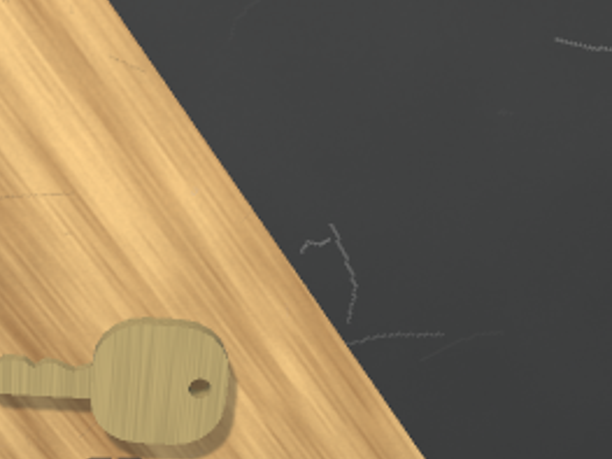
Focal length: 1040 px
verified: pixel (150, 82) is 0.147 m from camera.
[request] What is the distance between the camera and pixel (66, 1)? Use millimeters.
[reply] 141mm.
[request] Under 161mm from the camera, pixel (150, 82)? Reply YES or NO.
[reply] YES.
